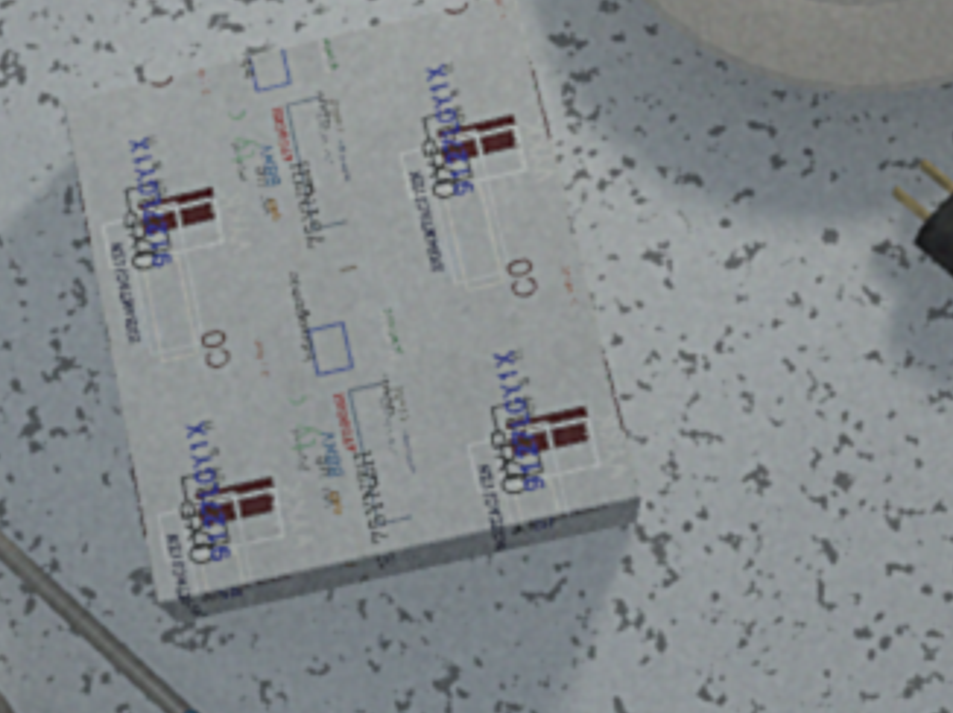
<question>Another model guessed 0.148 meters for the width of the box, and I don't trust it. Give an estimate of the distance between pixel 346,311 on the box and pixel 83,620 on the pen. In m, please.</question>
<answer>0.134</answer>
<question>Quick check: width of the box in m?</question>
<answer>0.153</answer>
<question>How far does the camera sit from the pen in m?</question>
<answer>0.72</answer>
